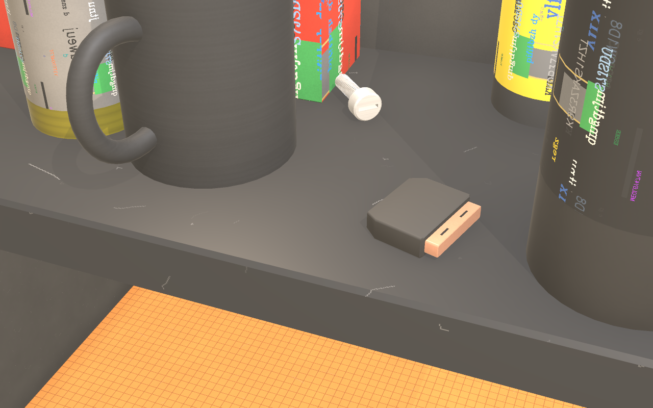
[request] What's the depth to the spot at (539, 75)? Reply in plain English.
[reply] Approximately 401mm.
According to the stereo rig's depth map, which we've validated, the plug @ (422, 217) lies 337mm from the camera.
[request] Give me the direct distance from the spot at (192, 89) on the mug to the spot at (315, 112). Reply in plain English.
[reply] I get 96mm.
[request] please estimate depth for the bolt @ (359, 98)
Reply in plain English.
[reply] The camera is 412mm from the bolt @ (359, 98).
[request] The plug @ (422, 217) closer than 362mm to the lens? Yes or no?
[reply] yes
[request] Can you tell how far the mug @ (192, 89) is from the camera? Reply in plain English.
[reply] 345mm from the camera.
